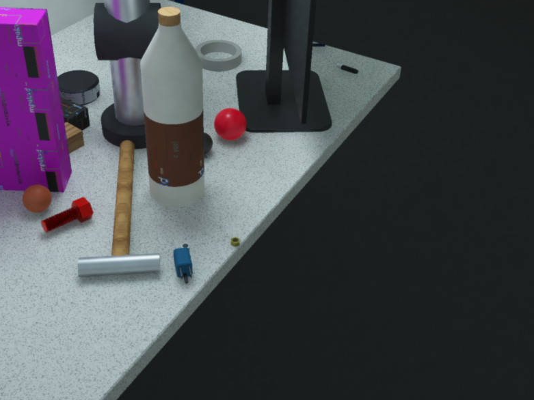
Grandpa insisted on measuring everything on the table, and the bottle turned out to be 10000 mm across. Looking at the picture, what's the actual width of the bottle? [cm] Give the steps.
10000 mm can't be right, so I'll go by the picture.
Depth ~ 103.5 cm
Edge pixels: (143, 107), (202, 105)
Size in pixels = sqrt((202 - 143)**2 + (107 - 105)**2) = 59 px
Focal length ~ 710 px
Actual size = depth * size in pixels / focal length = 103.5 * 59 / 710 = 8.6 cm
